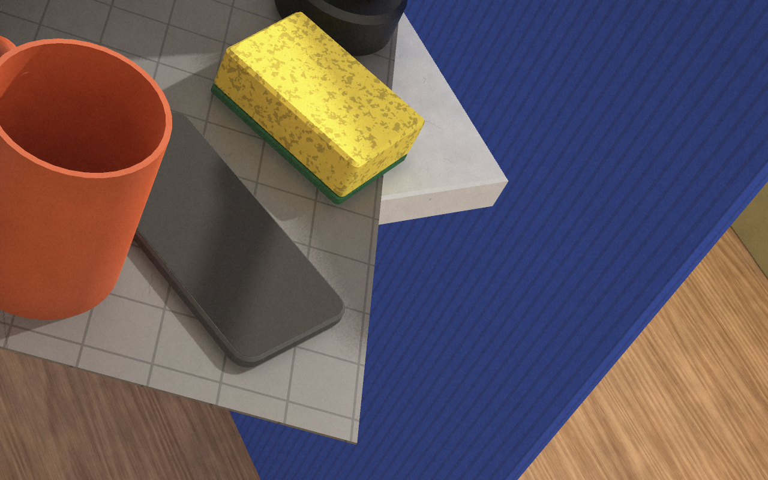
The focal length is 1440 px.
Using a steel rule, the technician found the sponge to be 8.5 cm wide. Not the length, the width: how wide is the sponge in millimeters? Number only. 85
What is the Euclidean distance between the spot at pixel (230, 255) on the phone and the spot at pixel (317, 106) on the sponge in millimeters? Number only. 125
